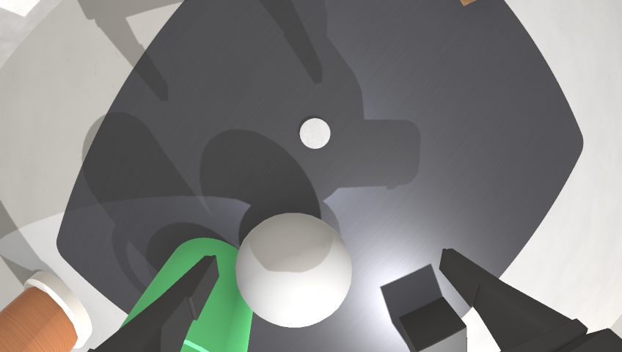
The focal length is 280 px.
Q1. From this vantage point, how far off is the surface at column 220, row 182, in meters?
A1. 0.17

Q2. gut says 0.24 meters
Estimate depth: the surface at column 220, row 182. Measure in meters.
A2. 0.17

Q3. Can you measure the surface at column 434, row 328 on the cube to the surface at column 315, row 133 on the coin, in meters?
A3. 0.17

